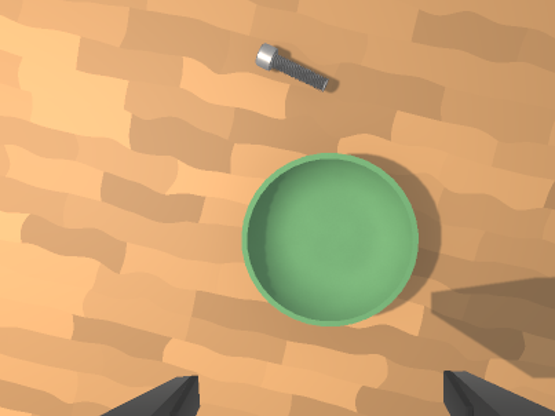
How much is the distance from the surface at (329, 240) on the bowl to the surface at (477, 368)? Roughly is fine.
0.12m.
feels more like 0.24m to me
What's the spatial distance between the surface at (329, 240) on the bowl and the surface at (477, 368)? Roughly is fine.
0.12m.
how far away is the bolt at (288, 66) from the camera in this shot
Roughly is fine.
0.22m.
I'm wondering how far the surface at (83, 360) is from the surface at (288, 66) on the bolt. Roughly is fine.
0.21m.
